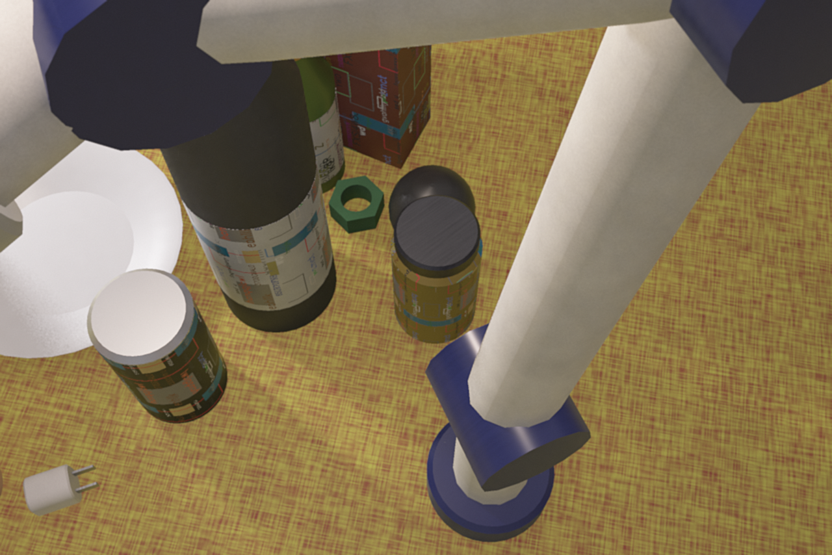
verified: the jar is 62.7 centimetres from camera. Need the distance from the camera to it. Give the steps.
Distance from the camera = 62.7 cm (your figure)
No estimate is needed, so the answer is 62.7 cm.
